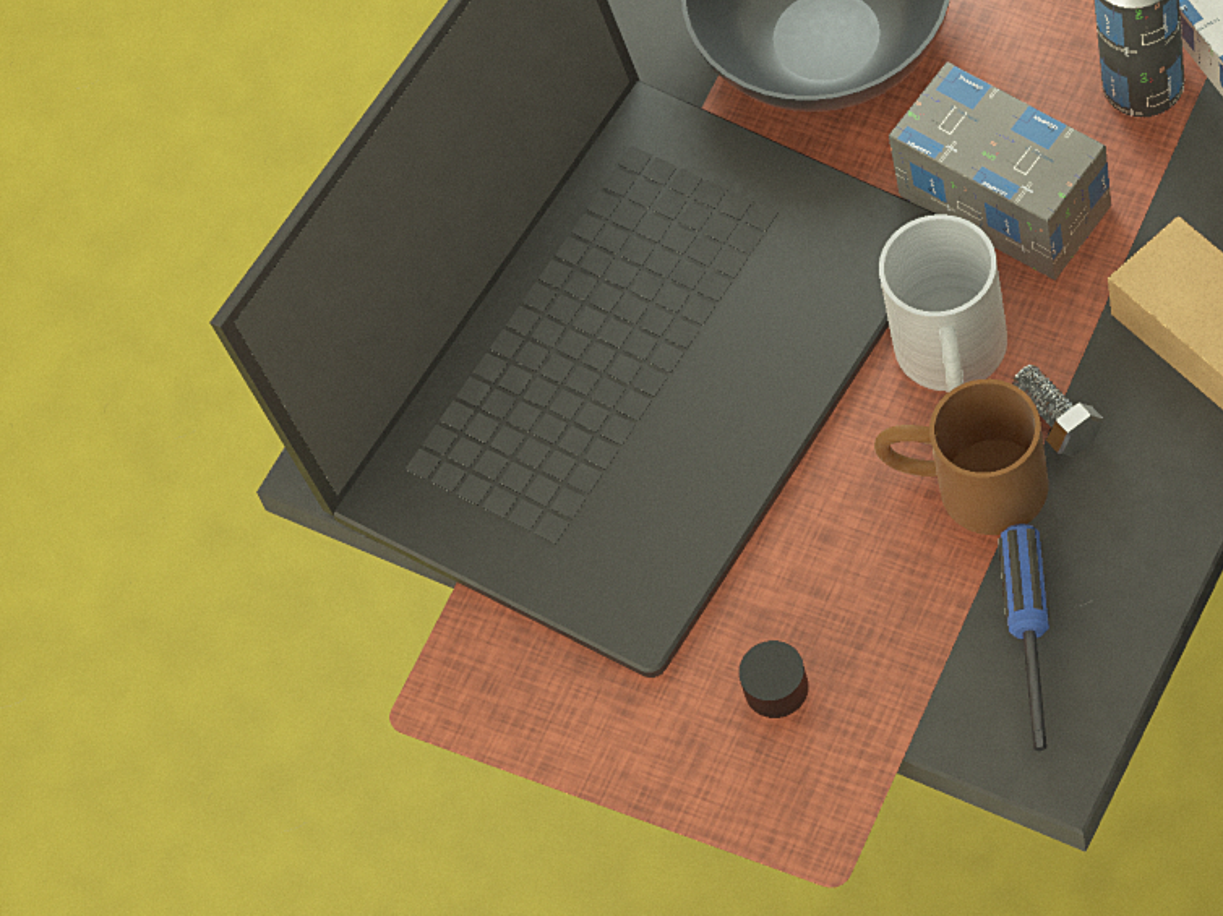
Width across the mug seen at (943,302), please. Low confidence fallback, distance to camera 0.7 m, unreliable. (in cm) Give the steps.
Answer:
Distance from the camera ≈ 241.7 cm
Edges: (888, 312), (1000, 291)
Apparent span = √((1000 − 888)² + (312 − 291)²) = 114 px
Focal length ≈ 4020 px
True span = distance from the camera × apparent span ÷ focal length = 241.7 × 114 ÷ 4020 = 6.9 cm
